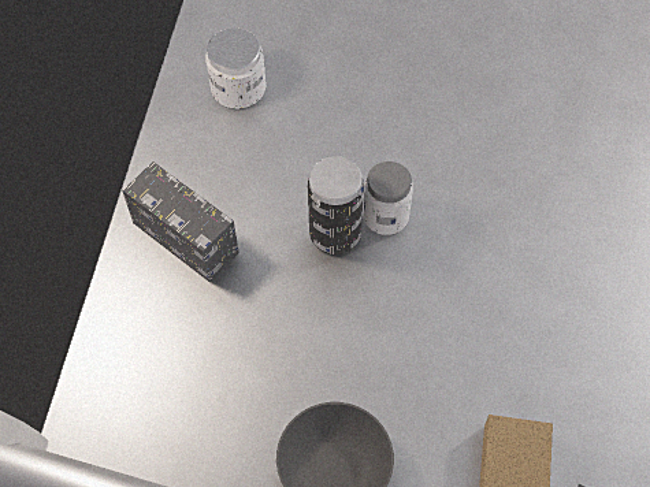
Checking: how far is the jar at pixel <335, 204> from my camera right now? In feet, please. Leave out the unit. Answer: 4.5
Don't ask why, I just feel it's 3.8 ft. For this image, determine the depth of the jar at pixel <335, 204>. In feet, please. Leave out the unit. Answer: 4.5
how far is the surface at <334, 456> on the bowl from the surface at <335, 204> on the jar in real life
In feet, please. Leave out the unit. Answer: 1.1
